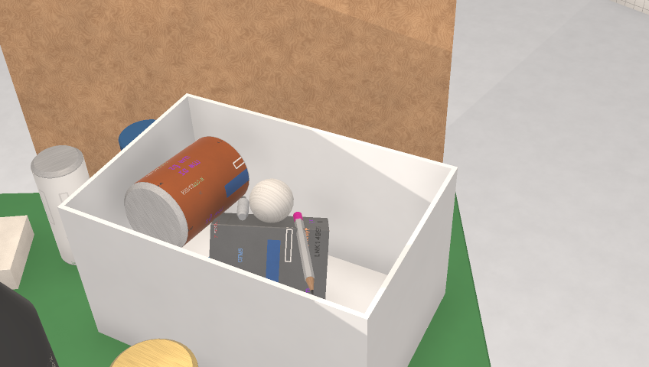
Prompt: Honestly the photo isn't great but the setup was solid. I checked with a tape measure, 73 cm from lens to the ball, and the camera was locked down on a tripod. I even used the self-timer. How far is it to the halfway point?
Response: 36.5 cm

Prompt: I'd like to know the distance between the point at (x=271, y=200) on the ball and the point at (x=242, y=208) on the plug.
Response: About 4.3 cm

